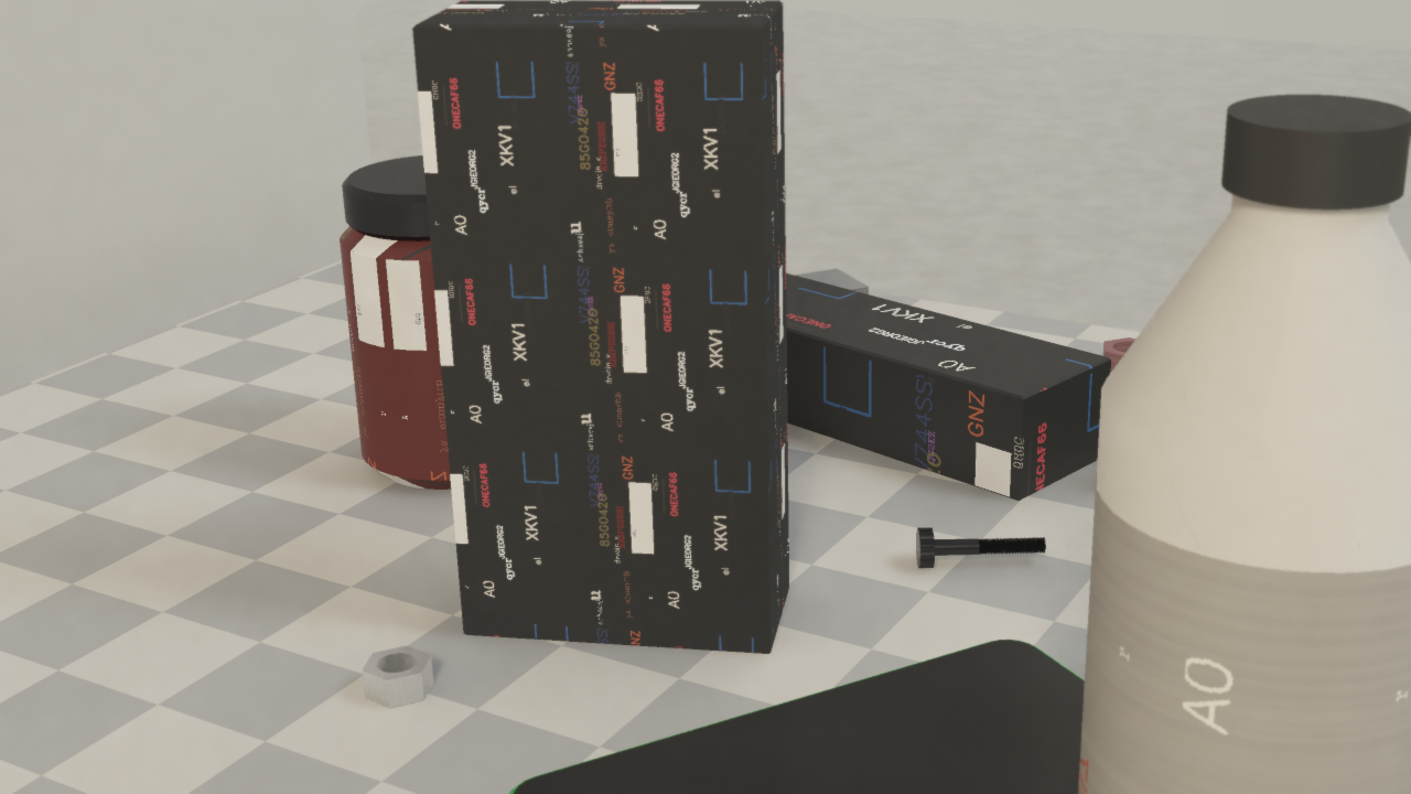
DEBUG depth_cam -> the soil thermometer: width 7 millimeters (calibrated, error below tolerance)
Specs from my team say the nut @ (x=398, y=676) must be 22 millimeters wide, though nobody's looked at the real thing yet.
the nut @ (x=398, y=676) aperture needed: 18 millimeters.
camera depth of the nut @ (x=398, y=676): 466 millimeters.
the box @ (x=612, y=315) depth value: 461 millimeters.
